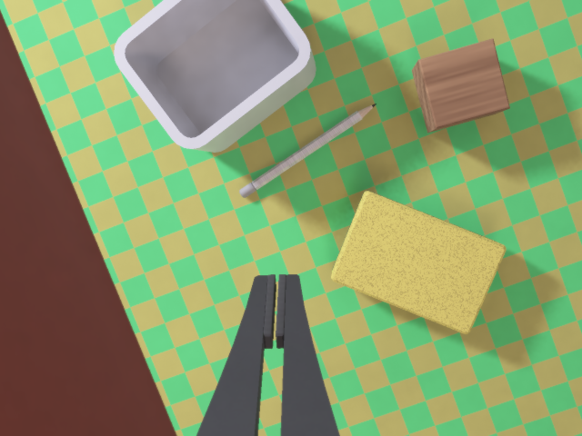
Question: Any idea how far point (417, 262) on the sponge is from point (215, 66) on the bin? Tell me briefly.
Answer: Estimated: 221 millimeters.

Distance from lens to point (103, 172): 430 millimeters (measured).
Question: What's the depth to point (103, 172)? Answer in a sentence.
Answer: The depth is 430 millimeters.

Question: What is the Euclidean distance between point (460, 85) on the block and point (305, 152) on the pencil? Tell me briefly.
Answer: 127 millimeters

